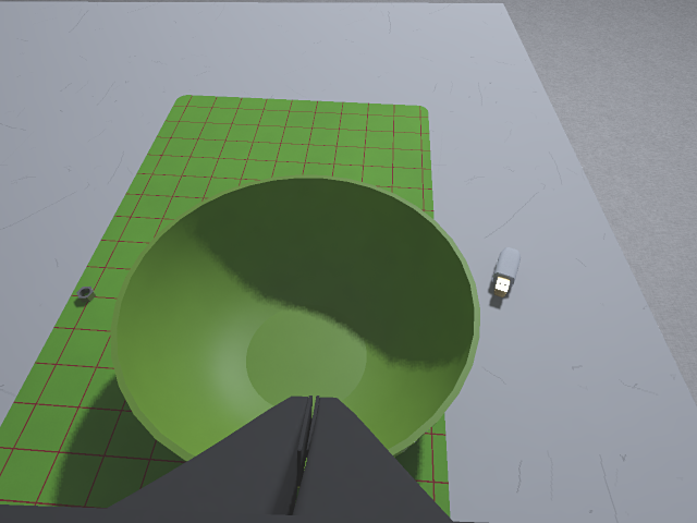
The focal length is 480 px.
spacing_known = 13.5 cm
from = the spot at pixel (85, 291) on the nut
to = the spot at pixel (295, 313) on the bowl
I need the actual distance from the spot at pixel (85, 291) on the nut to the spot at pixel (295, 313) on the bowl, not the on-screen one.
13.5 cm
